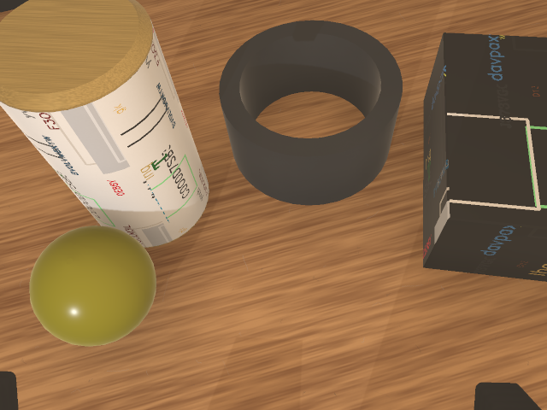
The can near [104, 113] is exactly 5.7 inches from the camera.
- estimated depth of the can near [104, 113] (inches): 5.7
